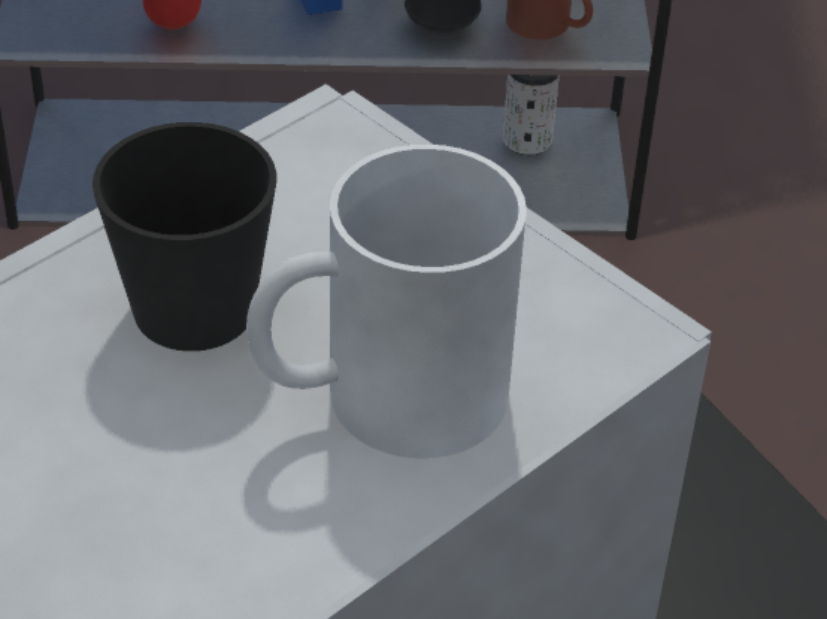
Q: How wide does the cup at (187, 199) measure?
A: 71 millimeters.
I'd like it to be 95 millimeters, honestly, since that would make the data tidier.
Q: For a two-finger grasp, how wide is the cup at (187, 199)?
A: 71 millimeters.
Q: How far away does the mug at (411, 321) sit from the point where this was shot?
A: 733 millimeters.
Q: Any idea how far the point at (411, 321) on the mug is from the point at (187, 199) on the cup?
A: 158 millimeters.
